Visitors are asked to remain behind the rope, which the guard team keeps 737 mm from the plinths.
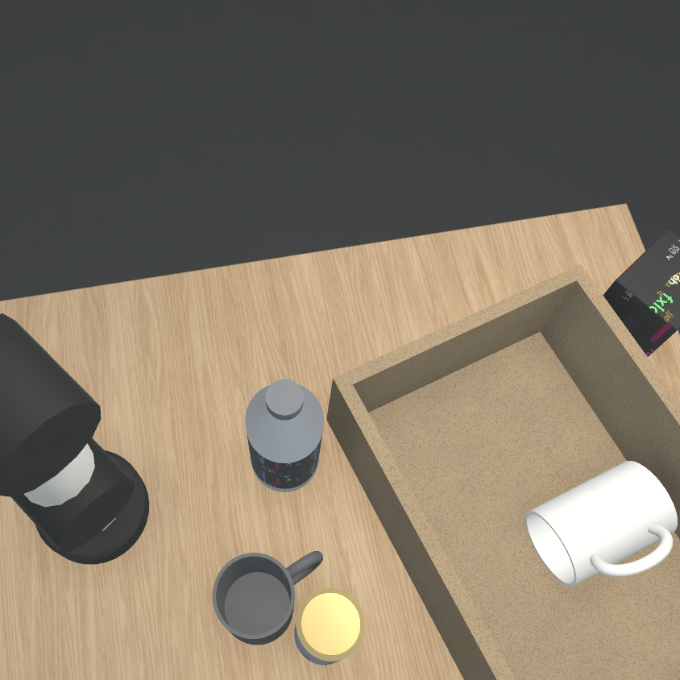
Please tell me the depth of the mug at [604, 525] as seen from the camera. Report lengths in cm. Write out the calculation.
Actual span ≈ 12.8 cm
Opposite edges: (543, 562), (670, 498)
Span in pixels = √((670 - 543)² + (562 - 498)²) = 142 px
Focal length ≈ 800 px
Distance from the camera = focal length × actual span / span in pixels = 800 × 12.8 / 142 = 72.1 cm
